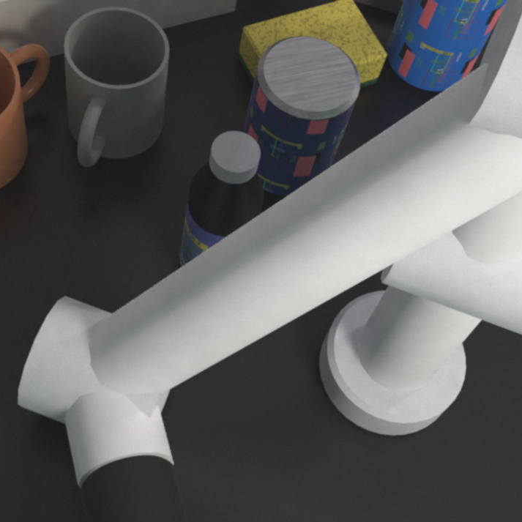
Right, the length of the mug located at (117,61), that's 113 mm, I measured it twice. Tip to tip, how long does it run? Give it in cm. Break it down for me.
Real span = 11.3 cm (your figure)
So the length is 11.3 cm.
